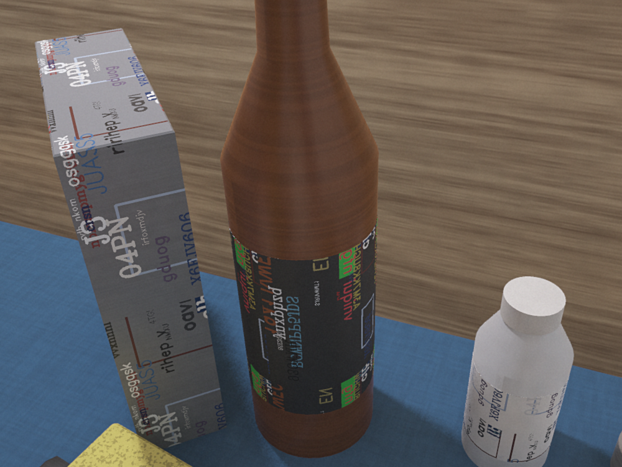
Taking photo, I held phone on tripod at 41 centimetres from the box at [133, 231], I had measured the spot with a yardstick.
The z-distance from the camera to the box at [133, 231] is 41 centimetres.
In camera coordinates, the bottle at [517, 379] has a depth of 43.4 centimetres.
